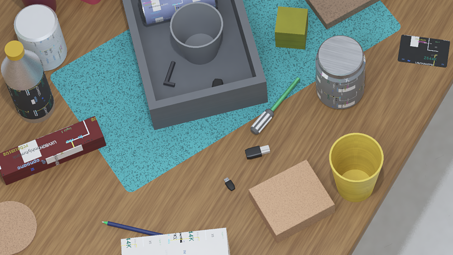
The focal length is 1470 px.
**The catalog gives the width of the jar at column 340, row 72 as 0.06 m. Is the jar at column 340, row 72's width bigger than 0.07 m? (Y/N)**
N

